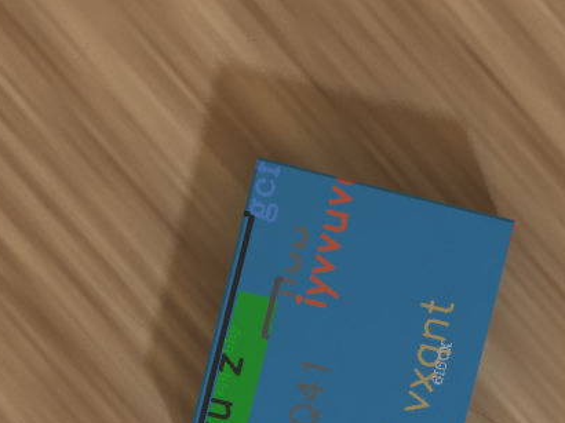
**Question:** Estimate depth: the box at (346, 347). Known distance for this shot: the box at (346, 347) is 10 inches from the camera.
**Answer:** That's given as 10 inches.

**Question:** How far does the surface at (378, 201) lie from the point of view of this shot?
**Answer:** The depth is 10 inches.

